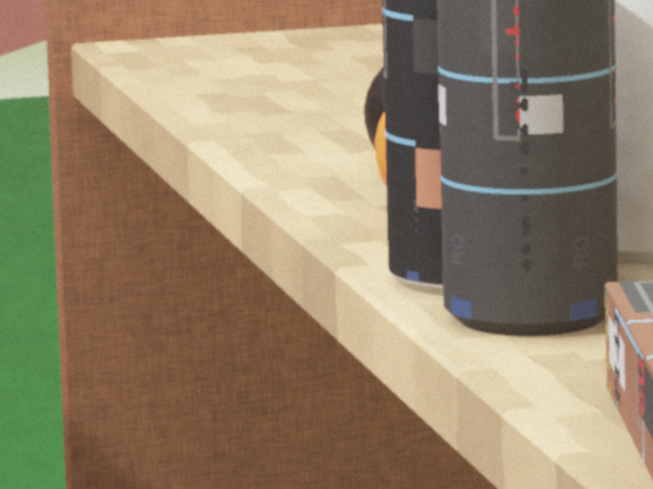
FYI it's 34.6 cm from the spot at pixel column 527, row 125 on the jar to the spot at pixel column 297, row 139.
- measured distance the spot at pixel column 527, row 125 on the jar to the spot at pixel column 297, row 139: 34.6 cm
